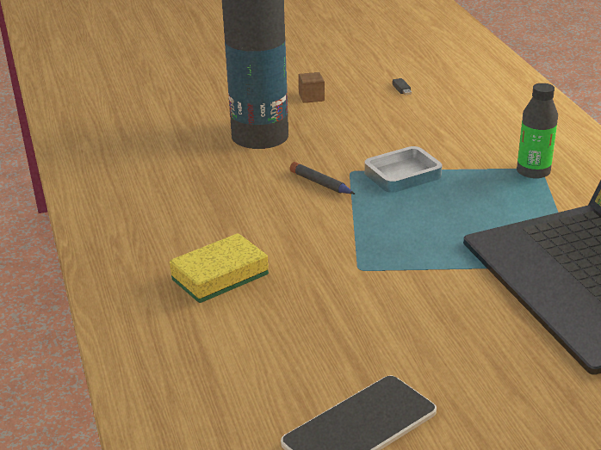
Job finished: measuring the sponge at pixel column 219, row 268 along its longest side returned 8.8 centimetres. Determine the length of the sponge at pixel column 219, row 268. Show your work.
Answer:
Actual size: about 8.8 cm (as stated)
Answer: 8.8 cm
